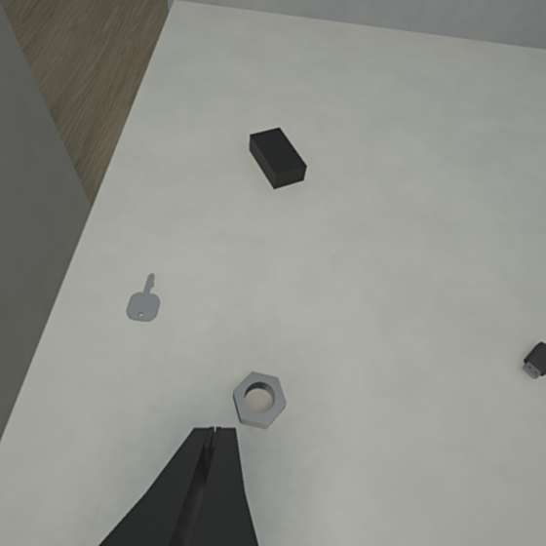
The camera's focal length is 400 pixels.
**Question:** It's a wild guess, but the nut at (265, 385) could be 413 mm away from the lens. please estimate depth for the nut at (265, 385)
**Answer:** about 329 mm

